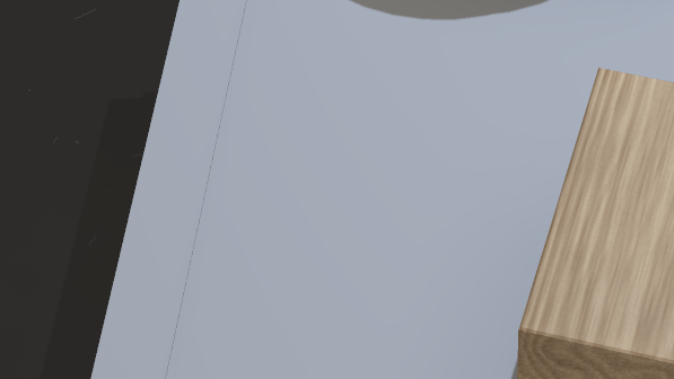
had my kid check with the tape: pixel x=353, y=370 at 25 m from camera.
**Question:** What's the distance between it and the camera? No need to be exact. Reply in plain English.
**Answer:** 25 m can't be right. It looks like about 25in.

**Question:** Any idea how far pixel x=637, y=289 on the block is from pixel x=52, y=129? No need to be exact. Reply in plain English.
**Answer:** About 17in, straight-line.

